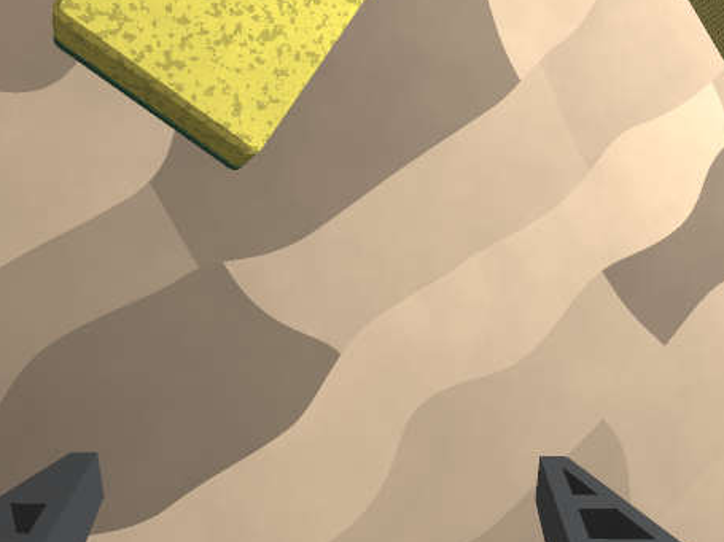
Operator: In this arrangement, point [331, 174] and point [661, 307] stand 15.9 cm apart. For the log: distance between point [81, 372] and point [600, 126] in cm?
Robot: approximately 23.4 centimeters
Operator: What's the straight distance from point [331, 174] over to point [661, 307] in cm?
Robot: 15.9 centimeters
